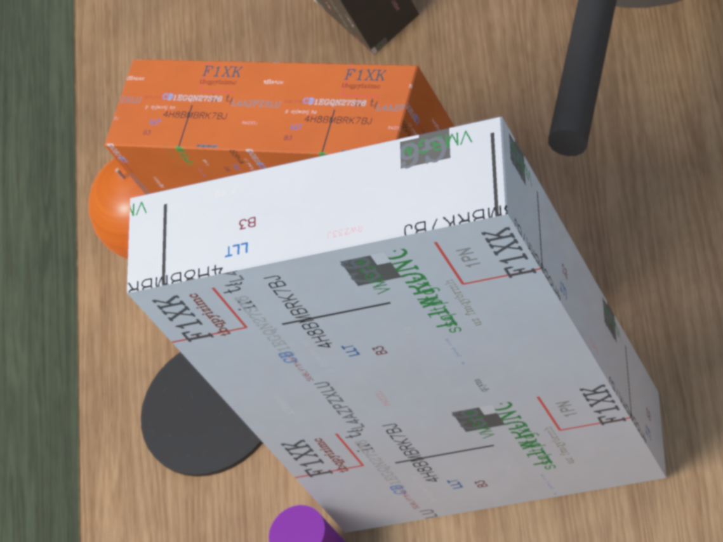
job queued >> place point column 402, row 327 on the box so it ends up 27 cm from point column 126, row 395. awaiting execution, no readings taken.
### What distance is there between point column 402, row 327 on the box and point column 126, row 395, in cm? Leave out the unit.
35.4

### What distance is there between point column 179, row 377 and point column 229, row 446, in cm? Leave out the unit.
6.4

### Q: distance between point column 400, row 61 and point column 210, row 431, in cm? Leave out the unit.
27.4

